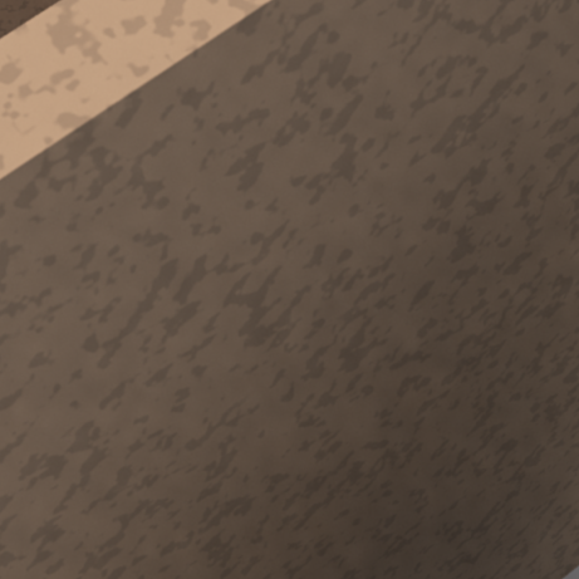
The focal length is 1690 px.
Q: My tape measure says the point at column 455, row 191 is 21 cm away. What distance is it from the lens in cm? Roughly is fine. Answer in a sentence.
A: The camera sees the point at column 455, row 191 at a depth of 21 cm.
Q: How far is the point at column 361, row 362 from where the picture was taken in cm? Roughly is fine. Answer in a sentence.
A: Seen from the camera, the point at column 361, row 362 lies at a depth of 23 cm.
